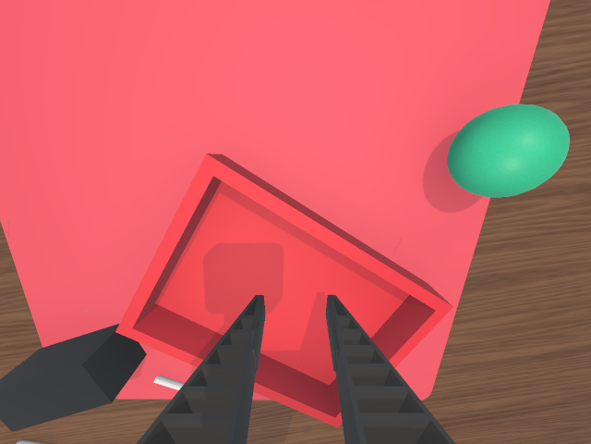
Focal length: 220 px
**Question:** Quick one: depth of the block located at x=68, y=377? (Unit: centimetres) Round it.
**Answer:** Roughly 12 centimeters from the viewpoint.

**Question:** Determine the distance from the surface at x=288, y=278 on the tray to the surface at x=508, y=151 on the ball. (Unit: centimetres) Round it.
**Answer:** The distance is about 12 centimeters.

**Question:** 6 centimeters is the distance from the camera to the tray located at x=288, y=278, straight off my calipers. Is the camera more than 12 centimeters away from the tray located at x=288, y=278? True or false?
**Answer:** false

